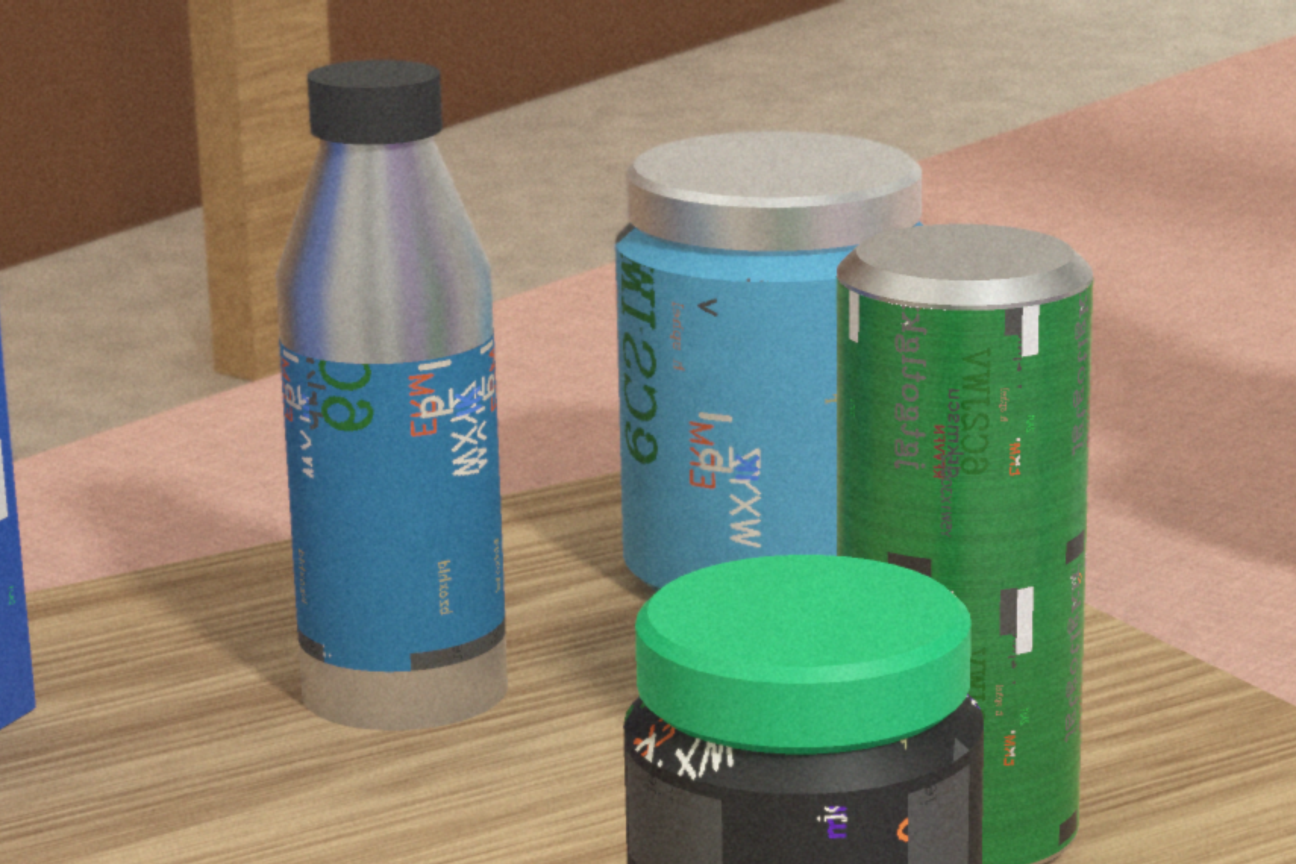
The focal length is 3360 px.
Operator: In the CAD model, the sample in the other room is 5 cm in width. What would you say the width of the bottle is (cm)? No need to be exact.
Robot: 5
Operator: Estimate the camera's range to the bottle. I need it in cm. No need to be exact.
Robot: 77
